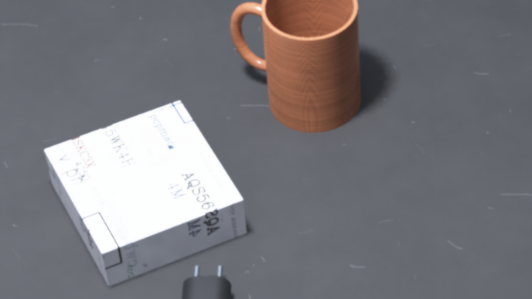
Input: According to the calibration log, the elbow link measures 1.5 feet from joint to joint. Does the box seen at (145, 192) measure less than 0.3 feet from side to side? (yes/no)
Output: No
